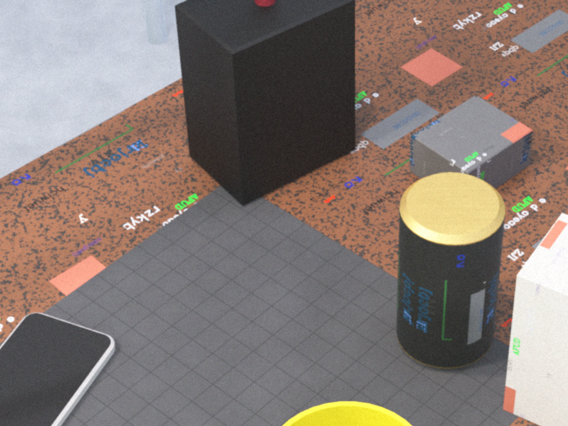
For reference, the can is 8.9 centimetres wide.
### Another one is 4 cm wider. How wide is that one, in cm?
That comes to 12.9 cm.

